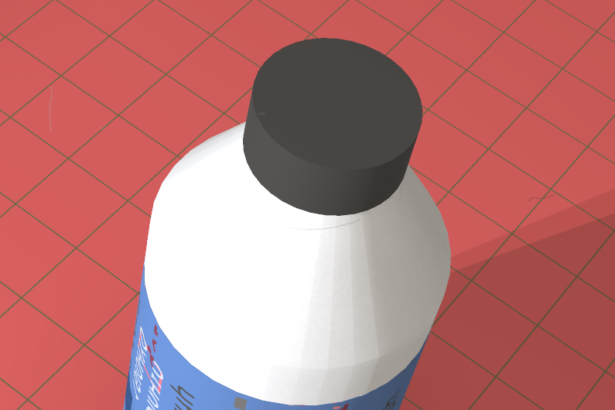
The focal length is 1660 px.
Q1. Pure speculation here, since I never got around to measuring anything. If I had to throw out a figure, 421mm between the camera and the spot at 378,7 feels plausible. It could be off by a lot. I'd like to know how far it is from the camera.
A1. 493mm

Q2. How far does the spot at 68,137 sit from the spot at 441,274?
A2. 159mm

